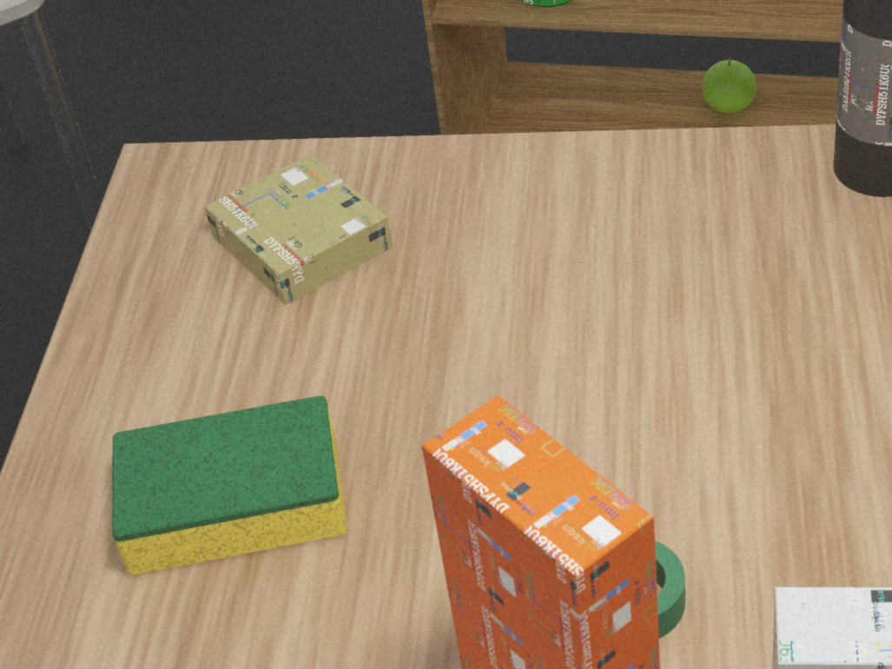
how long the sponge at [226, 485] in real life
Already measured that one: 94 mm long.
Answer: 94 mm.
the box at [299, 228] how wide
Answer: 69 mm.
